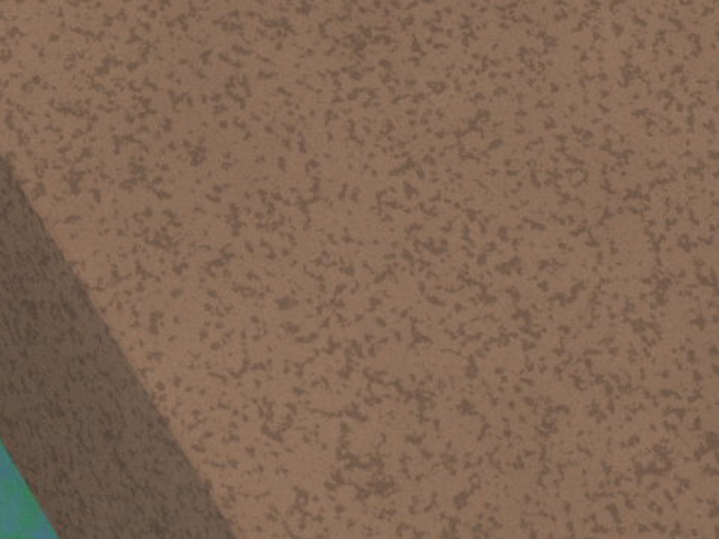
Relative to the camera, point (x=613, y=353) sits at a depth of 69.7 centimeters.
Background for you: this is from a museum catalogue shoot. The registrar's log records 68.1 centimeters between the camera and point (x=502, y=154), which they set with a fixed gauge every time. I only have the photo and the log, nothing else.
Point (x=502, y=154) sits 68.1 centimeters from the camera.
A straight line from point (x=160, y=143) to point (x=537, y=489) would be 8.7 centimeters long.
